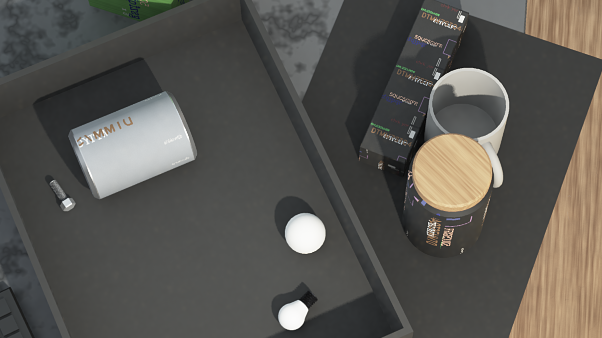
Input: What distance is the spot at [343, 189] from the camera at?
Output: 1.68 m
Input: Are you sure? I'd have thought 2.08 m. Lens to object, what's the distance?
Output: 1.68 m
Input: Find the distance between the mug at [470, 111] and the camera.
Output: 1.79 m
